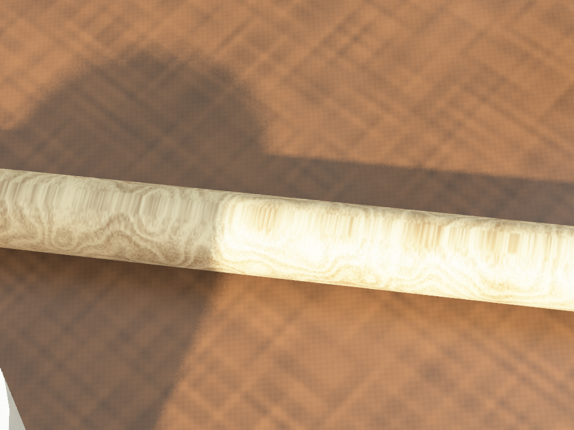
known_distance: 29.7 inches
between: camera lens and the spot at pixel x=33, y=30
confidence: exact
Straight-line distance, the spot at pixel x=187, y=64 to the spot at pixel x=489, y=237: 7.3 inches.
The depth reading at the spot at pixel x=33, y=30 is 29.7 inches.
